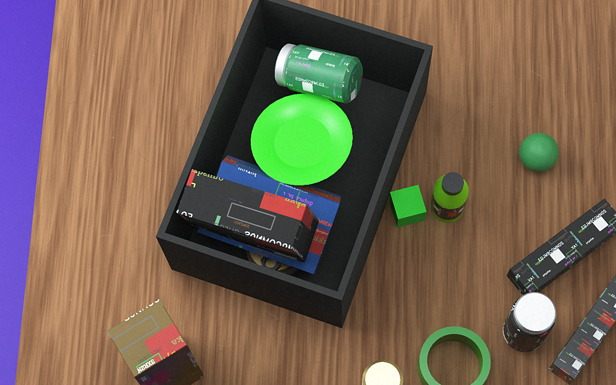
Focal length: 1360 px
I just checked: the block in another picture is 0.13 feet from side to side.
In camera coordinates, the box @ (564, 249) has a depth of 6.2 feet.
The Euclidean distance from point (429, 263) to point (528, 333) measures 0.7 feet.
